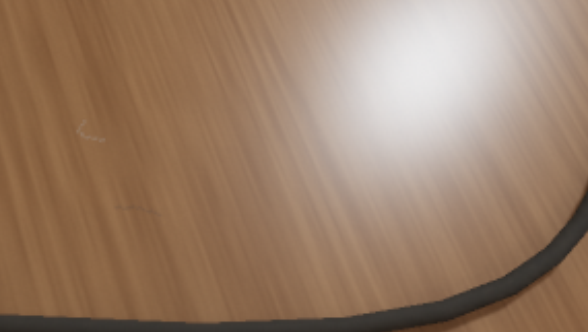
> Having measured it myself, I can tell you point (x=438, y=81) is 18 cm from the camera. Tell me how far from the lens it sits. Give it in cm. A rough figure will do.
18
